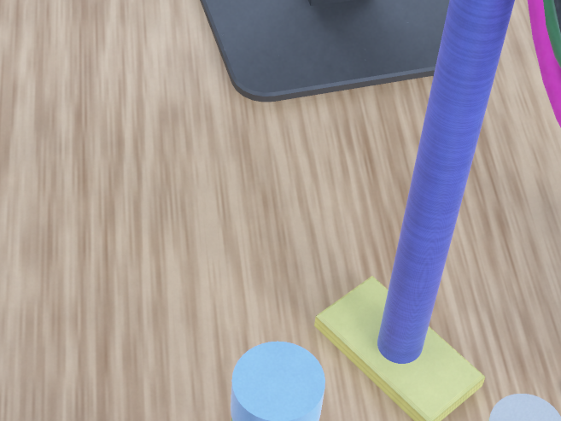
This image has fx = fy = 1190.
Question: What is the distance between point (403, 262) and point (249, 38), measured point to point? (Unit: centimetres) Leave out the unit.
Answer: 32.1

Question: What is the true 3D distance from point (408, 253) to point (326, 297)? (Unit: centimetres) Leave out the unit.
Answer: 13.6

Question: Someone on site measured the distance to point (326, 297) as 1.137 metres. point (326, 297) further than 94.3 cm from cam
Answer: yes

